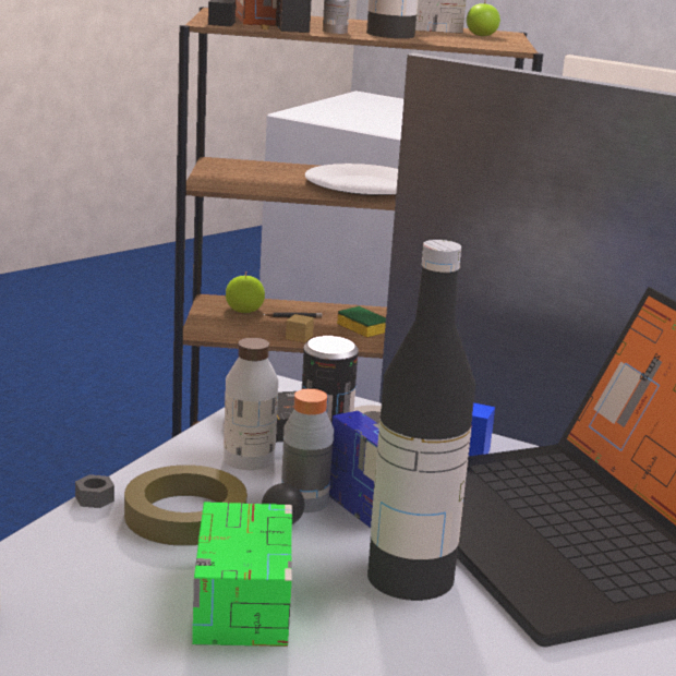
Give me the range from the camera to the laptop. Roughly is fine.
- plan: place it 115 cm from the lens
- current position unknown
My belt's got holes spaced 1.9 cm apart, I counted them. It's roughly 125 cm from the lens.
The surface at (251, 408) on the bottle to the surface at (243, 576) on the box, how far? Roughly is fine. The distance is about 30 cm.
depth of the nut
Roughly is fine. Around 119 cm.
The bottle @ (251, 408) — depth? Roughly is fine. Close to 127 cm.
